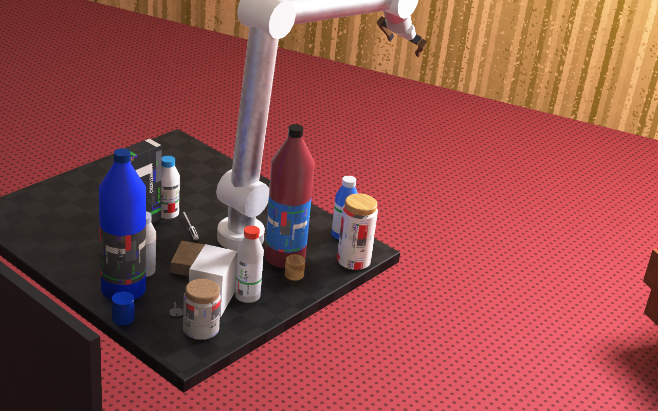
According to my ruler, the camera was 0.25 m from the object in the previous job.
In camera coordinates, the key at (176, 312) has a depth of 2.05 m.
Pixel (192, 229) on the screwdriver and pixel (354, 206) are 0.37 m apart.
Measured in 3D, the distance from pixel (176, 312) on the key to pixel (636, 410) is 1.67 m.
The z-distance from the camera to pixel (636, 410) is 3.13 m.
